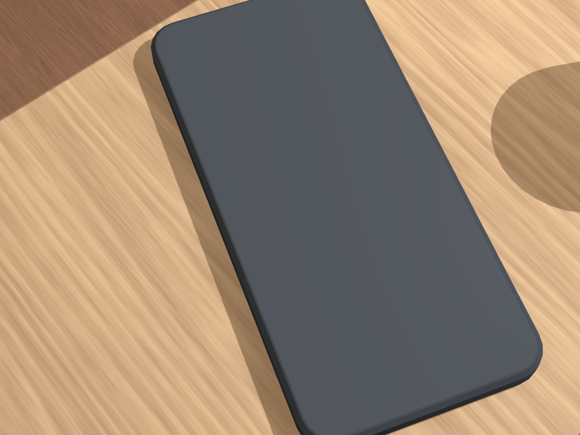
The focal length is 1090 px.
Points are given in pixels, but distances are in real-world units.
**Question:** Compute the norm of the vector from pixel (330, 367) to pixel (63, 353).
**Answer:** 8 centimeters

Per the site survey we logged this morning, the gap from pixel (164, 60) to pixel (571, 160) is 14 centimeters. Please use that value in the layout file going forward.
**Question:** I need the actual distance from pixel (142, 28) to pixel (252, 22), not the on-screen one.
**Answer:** 123.3 centimeters

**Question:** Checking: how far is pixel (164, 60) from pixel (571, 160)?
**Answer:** 14 centimeters

